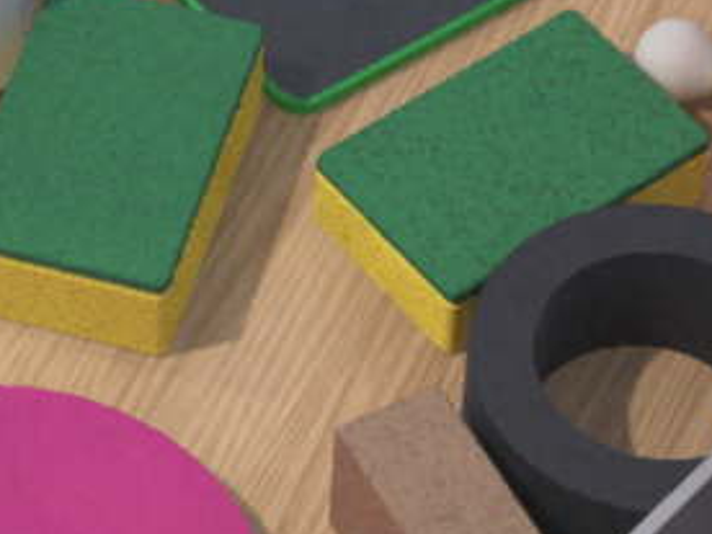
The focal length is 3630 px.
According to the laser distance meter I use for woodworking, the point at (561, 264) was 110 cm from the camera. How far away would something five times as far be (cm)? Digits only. 550
